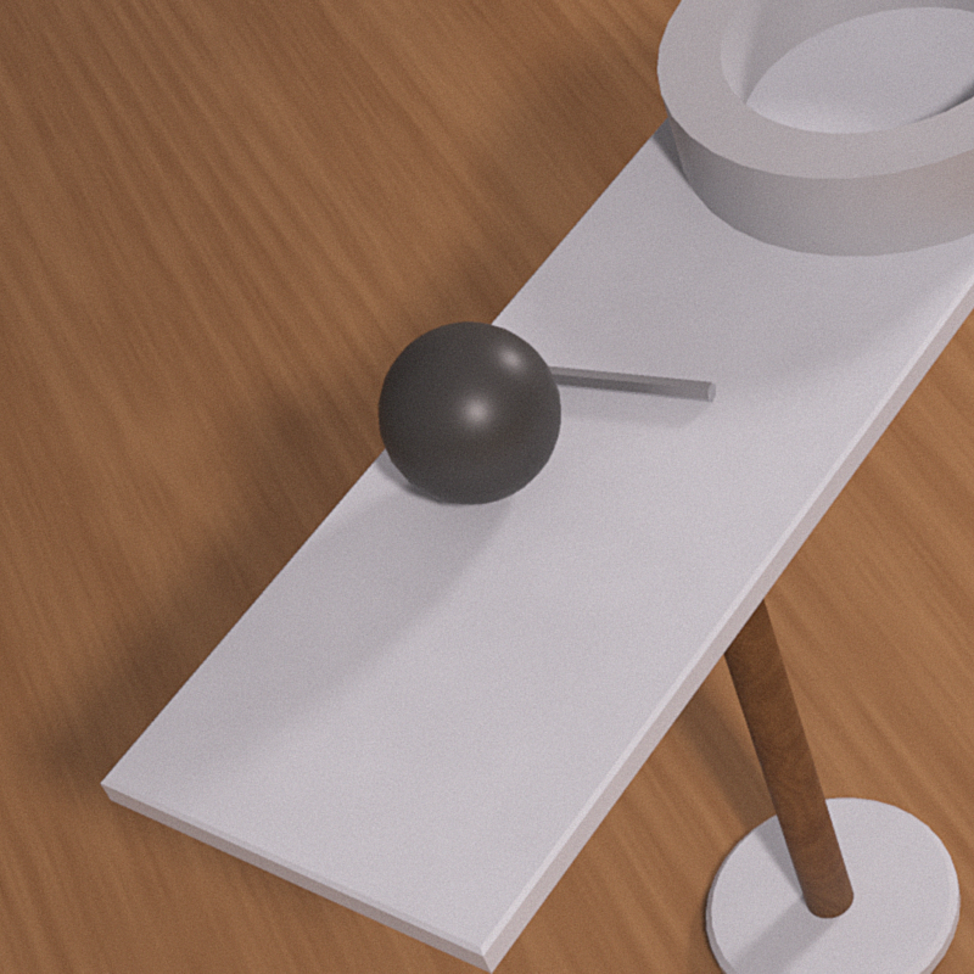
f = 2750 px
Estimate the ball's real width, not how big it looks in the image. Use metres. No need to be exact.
0.04
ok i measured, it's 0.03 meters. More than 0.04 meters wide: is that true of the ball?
no
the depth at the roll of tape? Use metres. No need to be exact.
0.47
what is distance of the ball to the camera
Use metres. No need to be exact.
0.44
